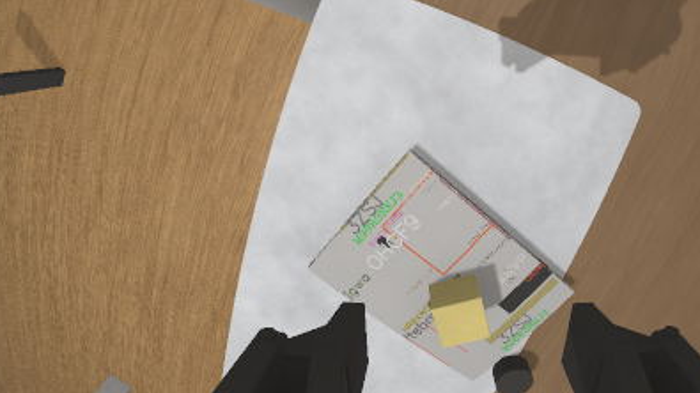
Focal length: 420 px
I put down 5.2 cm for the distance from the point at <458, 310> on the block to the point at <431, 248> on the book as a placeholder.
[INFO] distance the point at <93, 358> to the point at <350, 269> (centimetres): 212.6
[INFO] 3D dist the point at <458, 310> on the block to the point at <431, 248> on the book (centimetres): 6
